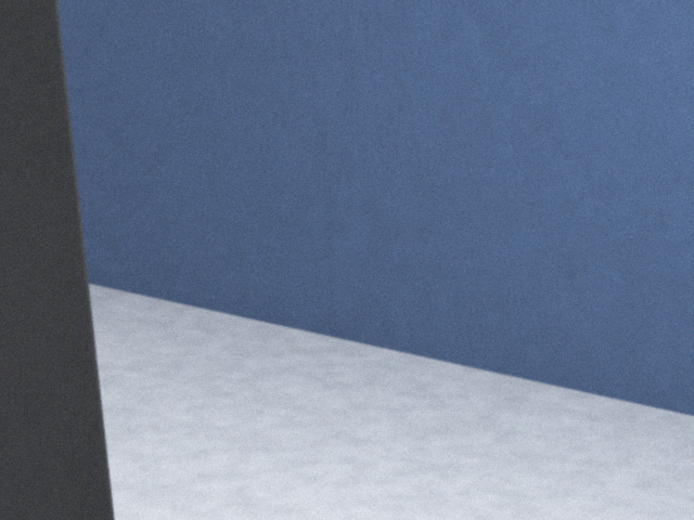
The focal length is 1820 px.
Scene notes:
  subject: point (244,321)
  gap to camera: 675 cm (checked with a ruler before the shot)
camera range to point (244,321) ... 675 cm
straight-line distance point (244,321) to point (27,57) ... 601 cm
